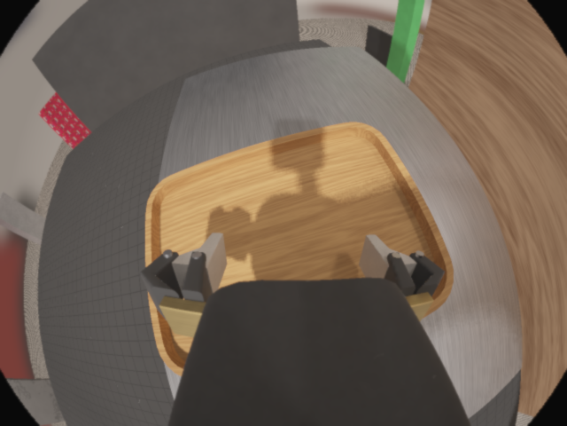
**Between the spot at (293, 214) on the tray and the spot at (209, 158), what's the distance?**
Straight line: 3.9 inches.

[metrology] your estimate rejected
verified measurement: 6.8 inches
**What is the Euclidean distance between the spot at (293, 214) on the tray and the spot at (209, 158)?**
Straight line: 6.8 inches.

